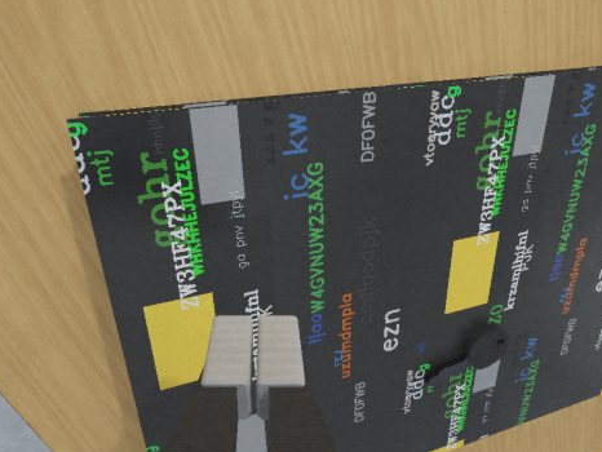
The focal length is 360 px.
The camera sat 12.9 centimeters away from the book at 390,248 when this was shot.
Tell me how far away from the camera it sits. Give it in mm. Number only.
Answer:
129
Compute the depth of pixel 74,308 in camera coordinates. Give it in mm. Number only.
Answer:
112
